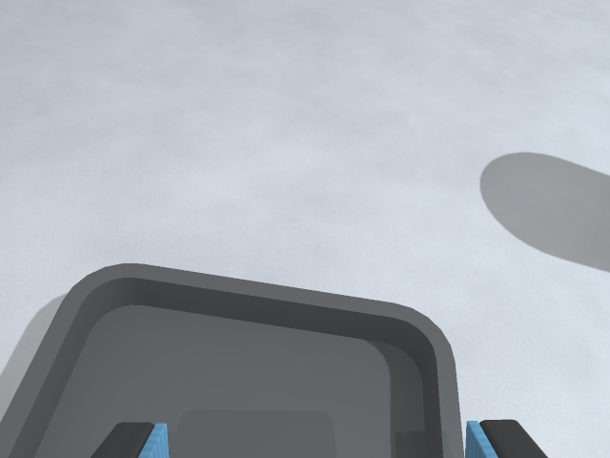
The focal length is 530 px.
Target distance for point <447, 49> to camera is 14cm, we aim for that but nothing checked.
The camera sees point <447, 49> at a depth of 36cm.
